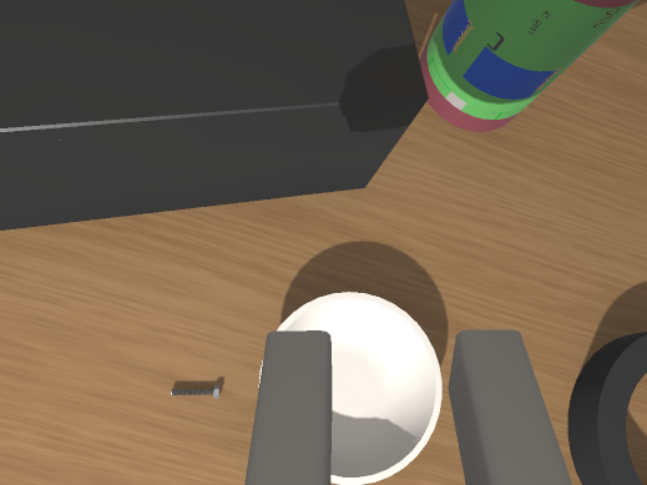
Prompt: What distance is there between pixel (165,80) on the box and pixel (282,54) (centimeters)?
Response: That's roughly 4.1 cm.

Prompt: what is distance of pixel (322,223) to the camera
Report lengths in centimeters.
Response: About 29.3 cm from the camera.

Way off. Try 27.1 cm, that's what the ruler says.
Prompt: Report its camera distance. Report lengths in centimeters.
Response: 27.1 cm, as you mentioned.

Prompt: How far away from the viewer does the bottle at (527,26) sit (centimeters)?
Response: The camera is 22.2 cm from the bottle at (527,26).

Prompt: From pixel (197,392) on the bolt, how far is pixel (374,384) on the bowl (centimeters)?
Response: Straight line: 7.5 cm.

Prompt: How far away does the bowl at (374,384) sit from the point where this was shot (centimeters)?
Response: 25.2 cm from the camera.

